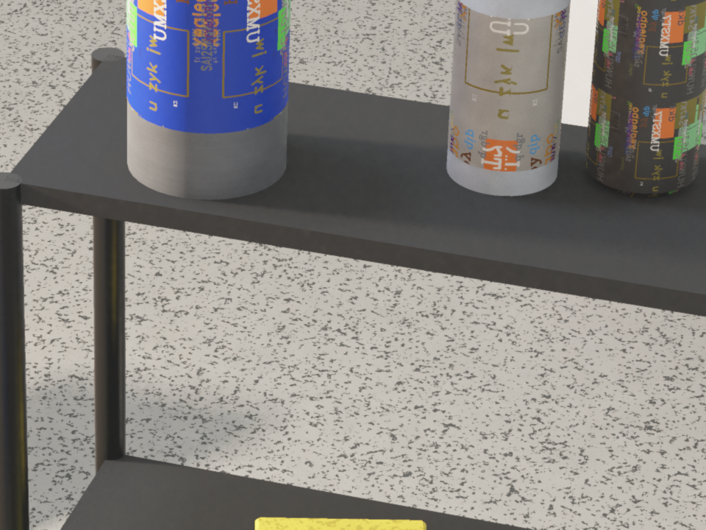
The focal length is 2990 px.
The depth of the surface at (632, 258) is 1.57 metres.
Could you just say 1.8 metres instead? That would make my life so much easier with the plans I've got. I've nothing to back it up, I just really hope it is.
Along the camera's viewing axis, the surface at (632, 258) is 1.57 metres out.
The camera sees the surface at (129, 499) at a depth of 1.86 metres.
